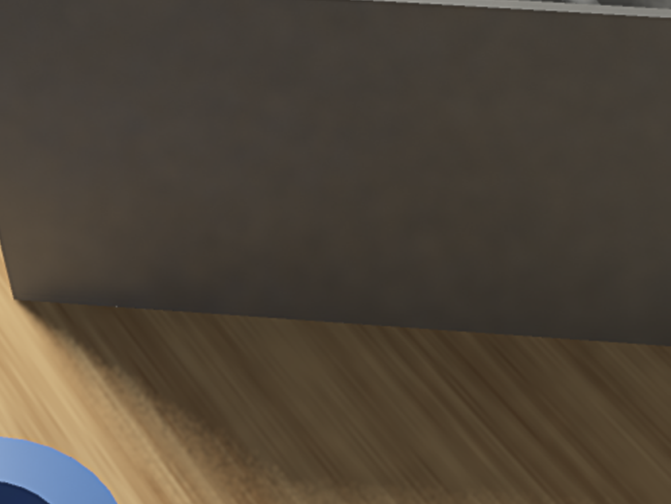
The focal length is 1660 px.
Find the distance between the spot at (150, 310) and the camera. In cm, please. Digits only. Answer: 69
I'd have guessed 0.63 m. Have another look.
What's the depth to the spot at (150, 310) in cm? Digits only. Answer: 69
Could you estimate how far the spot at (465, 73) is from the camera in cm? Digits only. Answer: 57.6
